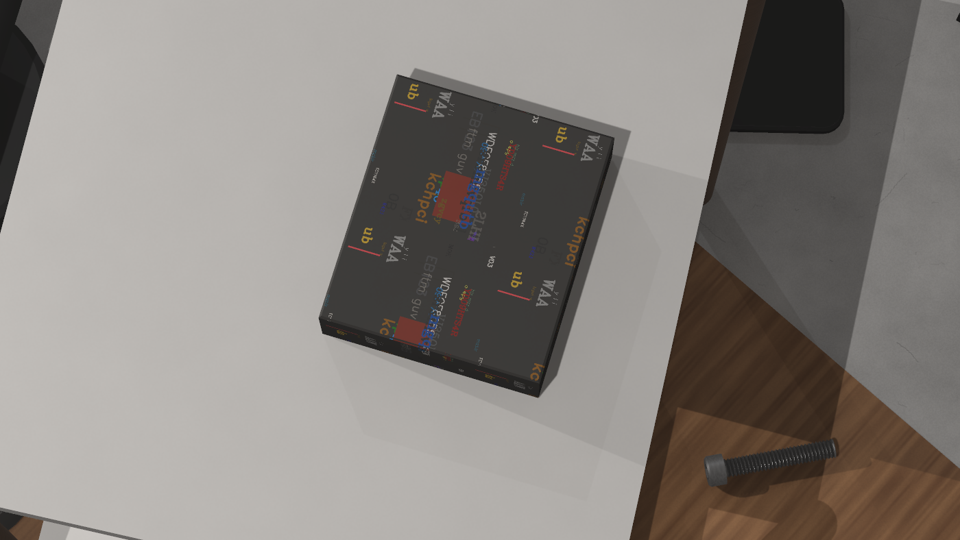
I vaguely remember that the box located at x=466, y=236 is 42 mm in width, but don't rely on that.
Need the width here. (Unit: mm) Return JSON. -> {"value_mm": 80}
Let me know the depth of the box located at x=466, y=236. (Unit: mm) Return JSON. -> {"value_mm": 1119}
